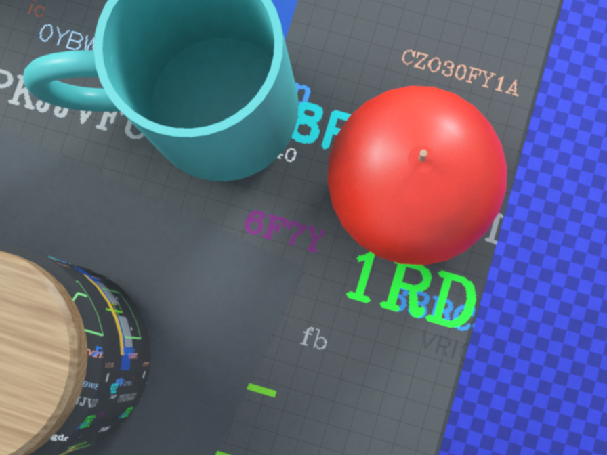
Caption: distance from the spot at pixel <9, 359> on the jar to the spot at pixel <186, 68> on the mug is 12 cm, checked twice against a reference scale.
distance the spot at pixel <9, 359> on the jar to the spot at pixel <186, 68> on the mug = 12 cm
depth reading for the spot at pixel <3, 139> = 31.3 cm
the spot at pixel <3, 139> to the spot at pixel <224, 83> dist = 7.3 cm
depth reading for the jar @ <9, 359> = 22.8 cm
